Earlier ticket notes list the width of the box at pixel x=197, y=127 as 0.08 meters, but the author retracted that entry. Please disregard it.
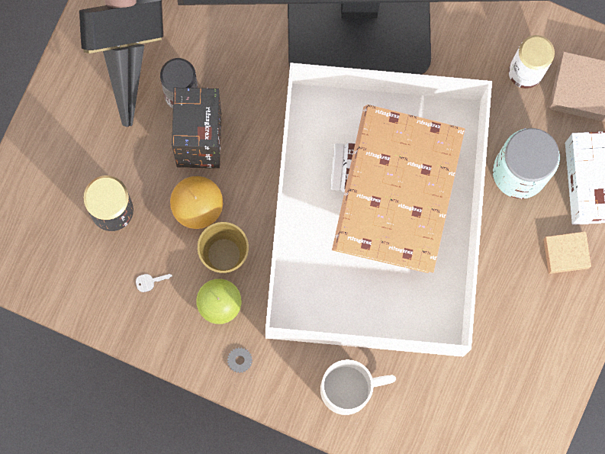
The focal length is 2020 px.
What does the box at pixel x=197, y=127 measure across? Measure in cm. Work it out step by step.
Depth ≈ 293.2 cm
Edges: (173, 127), (221, 128)
Size in pixels = sqrt((221 - 173)^2 + (128 - 127)^2) = 48 px
True size = depth * size in pixels / focal length = 293.2 * 48 / 2020 = 7.0 cm
